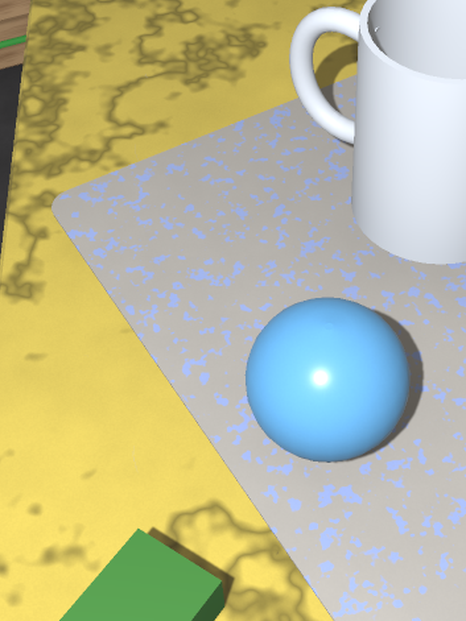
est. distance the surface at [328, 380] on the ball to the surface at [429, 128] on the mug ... 0.109 meters
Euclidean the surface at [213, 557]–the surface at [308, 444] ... 0.05 meters
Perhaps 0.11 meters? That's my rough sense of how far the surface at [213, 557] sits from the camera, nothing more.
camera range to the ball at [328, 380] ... 0.359 meters
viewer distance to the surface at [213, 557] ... 0.378 meters
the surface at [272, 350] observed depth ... 0.369 meters
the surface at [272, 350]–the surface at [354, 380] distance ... 0.029 meters
